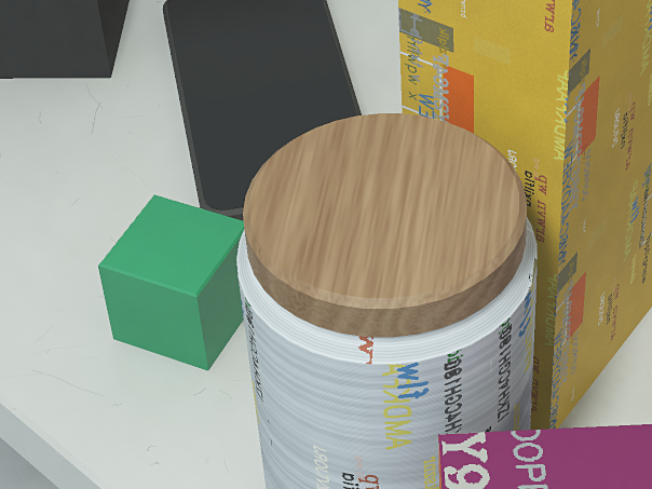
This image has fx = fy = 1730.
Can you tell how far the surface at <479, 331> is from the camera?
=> 47 centimetres
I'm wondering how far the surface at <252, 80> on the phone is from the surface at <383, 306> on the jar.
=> 28 centimetres
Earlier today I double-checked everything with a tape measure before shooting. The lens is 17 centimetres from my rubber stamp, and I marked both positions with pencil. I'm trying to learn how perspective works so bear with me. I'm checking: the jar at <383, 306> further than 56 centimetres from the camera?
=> No
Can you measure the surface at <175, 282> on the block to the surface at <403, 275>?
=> 15 centimetres
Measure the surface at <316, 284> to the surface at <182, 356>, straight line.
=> 17 centimetres
